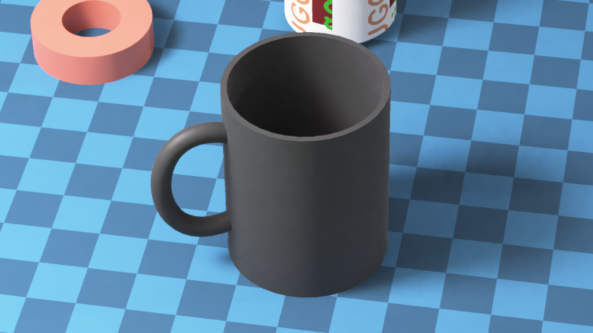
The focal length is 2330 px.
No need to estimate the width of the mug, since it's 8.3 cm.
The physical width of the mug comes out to 8.3 cm.
